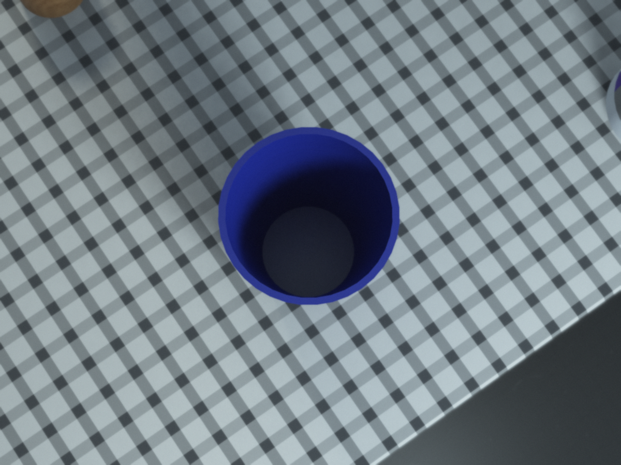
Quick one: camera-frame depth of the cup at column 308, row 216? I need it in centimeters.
I'd estimate 52.3 centimeters.
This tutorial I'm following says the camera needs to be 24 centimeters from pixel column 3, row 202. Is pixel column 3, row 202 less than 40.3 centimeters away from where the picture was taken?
no
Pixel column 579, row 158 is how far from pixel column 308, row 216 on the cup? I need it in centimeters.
roughly 14.5 centimeters
